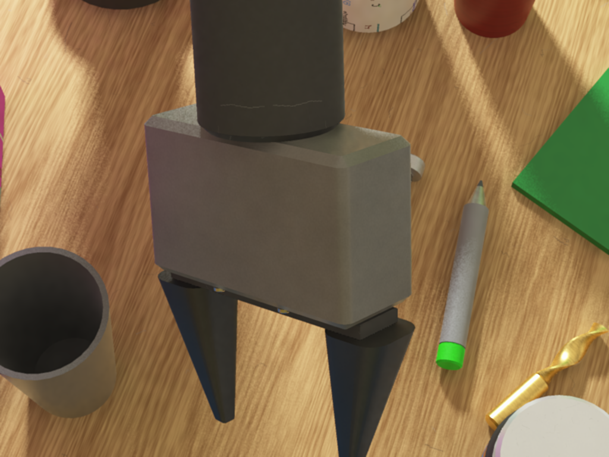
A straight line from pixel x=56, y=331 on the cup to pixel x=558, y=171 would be 30.2 cm long.
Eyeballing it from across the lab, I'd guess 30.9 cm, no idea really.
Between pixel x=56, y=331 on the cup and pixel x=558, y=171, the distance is 30.2 cm.
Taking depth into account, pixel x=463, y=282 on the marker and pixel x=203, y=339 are 23.7 cm apart.
